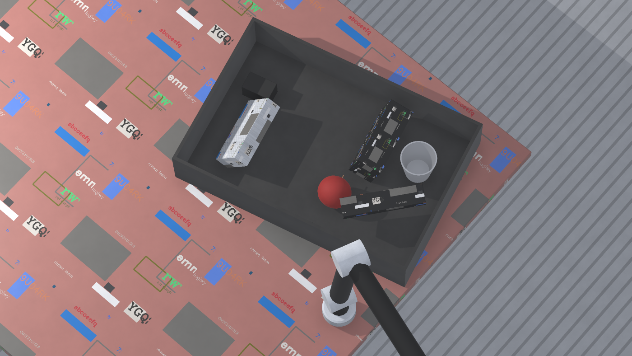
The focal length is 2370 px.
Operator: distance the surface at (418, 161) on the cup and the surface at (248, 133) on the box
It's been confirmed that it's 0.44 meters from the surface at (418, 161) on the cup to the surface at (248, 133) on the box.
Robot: 0.44 meters.
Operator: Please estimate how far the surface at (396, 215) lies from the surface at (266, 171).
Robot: Roughly 0.35 meters.
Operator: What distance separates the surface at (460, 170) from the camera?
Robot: Roughly 5.88 meters.
